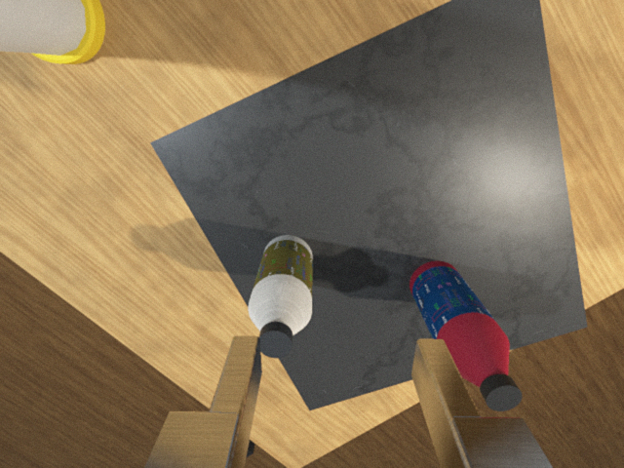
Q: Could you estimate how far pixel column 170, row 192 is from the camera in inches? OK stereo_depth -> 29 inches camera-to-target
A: 29 inches
